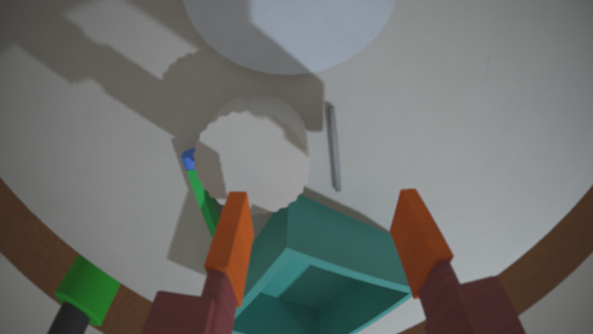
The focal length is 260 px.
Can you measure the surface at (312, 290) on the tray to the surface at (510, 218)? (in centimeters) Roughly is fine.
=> roughly 19 cm
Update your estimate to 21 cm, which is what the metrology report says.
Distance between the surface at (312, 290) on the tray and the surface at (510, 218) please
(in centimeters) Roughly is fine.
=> 21 cm
